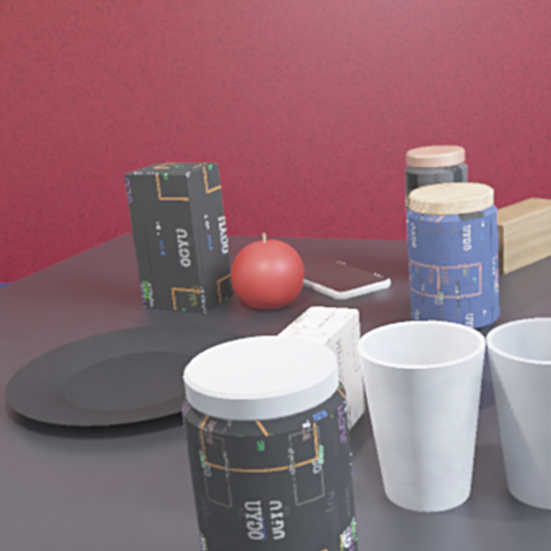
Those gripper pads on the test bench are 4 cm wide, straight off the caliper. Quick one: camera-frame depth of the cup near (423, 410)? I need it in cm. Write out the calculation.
Actual size ≈ 6.6 cm
Edges: (371, 416), (476, 416)
Size in pixels = 476 - 371 = 105 px
Focal length ≈ 880 px
Depth = focal length * actual size / size in pixels = 880 * 6.6 / 105 = 55.3 cm
